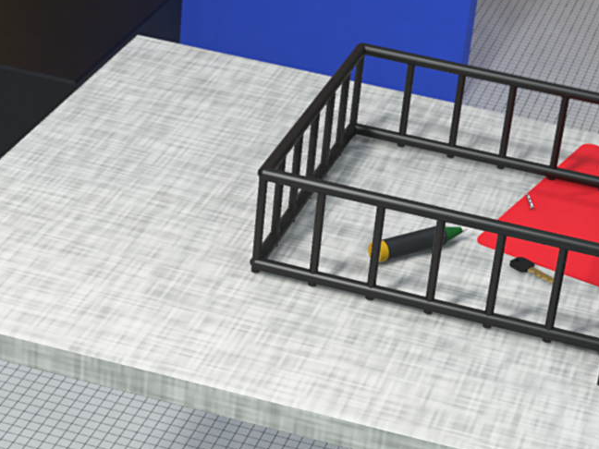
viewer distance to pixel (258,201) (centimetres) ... 145
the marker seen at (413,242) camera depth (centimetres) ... 153
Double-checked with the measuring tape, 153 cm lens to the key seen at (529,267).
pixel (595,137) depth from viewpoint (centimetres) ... 179
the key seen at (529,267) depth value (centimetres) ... 153
